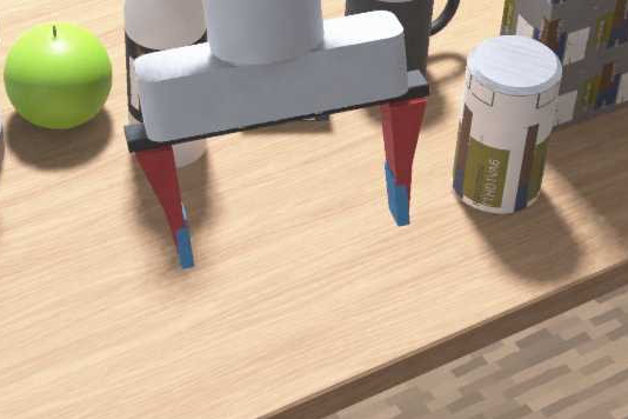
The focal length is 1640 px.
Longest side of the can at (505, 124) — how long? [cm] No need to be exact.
13
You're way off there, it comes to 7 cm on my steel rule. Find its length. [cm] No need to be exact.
7
